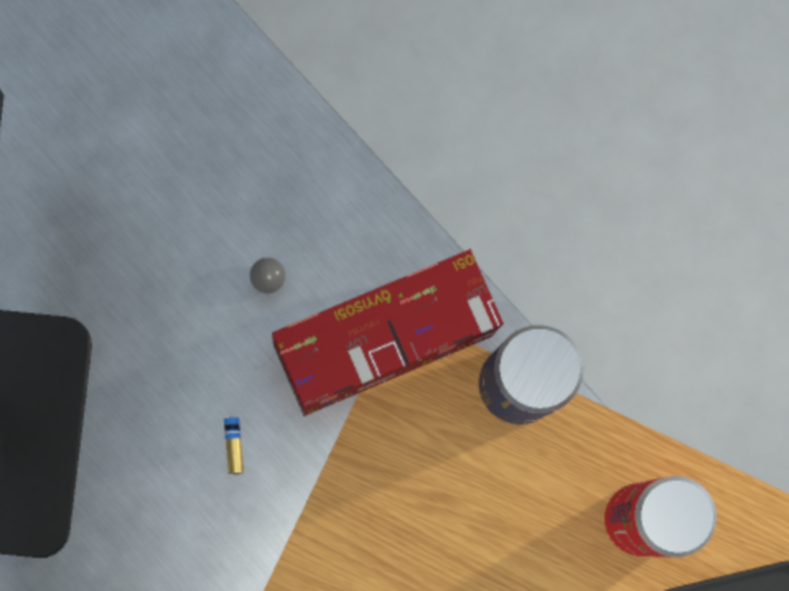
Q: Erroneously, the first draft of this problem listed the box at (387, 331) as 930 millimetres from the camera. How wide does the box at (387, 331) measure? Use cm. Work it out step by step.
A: Distance ≈ 116.8 cm
Opposite edges: (370, 292), (404, 372)
Size in the image = sqrt((404 - 370)^2 + (372 - 292)^2) = 87 px
Focal length ≈ 1360 px
Real size = distance * size in the image / focal length = 116.8 * 87 / 1360 = 7.5 cm
